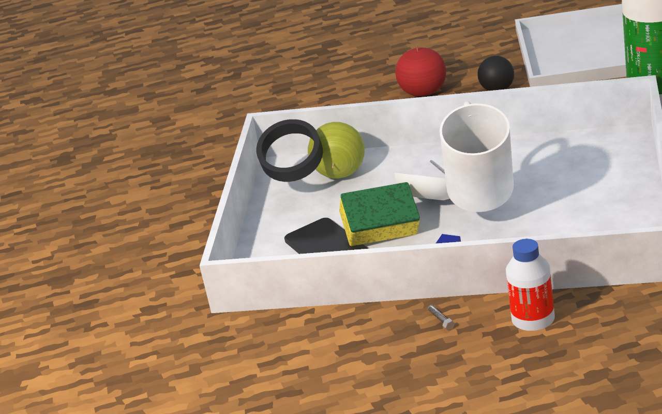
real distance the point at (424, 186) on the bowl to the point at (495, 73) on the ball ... 0.35 m
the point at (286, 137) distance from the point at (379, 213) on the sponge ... 0.31 m
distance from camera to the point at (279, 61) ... 2.49 m
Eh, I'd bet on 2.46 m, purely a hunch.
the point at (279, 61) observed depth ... 2.49 m
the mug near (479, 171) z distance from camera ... 1.85 m
